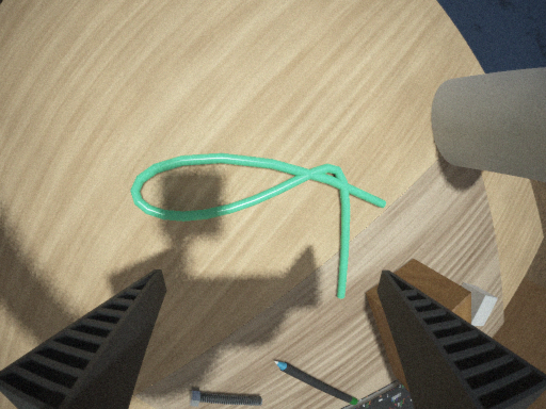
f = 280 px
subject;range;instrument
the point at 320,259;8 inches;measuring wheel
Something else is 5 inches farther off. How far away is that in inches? It works out to 13 inches.
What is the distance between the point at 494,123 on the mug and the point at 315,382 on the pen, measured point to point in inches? It comes to 10.3 inches.
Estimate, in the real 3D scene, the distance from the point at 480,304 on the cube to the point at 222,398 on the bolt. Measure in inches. 10.8 inches
